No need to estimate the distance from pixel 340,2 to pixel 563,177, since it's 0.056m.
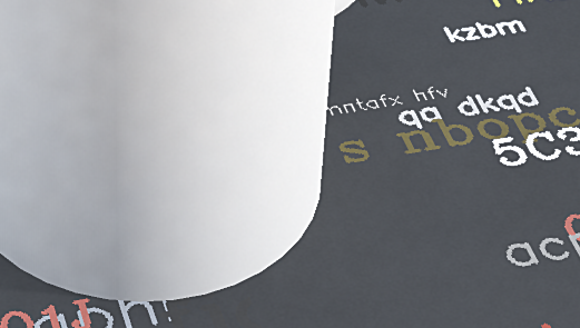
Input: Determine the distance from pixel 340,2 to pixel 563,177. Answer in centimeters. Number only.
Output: 5.6
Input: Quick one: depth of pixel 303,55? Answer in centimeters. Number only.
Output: 35.5
